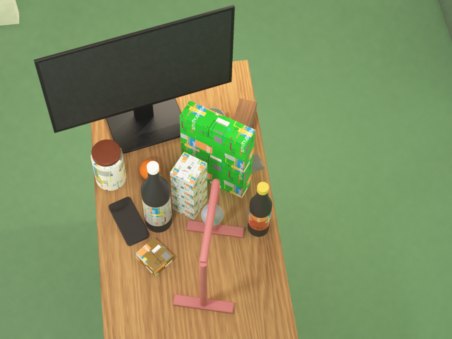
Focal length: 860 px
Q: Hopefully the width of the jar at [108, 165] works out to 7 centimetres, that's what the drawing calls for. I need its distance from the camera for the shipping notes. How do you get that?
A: Actual size: about 8.5 cm
Edge pixels: (93, 168), (123, 162)
Size in the image = sqrt((123 - 93)^2 + (168 - 162)^2) = 31 px
Distance from the camera = focal length * actual size / size in the image = 860 * 8.5 / 31 = 235.8 cm
